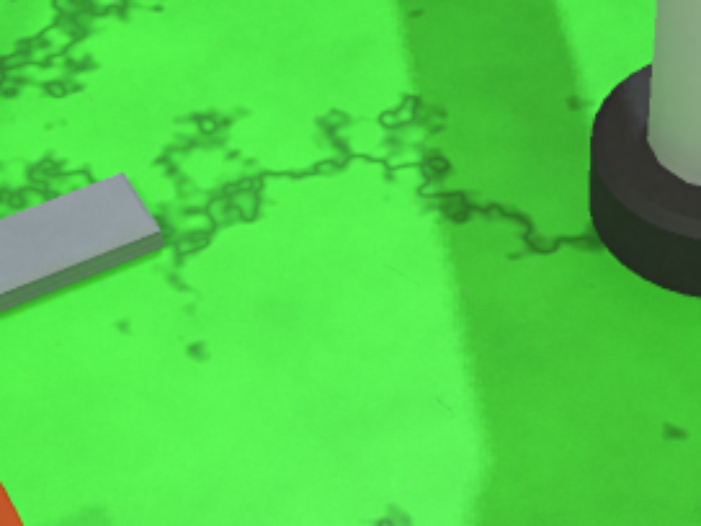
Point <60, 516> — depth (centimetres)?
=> 69.8
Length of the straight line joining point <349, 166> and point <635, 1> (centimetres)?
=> 12.8
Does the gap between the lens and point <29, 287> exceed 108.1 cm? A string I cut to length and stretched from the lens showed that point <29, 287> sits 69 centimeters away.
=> no
